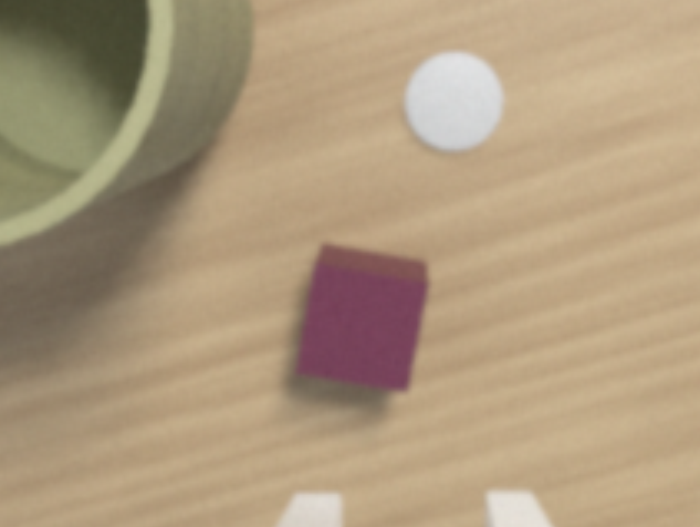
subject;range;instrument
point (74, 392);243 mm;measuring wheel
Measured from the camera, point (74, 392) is 243 mm away.
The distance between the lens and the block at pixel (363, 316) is 212 mm.
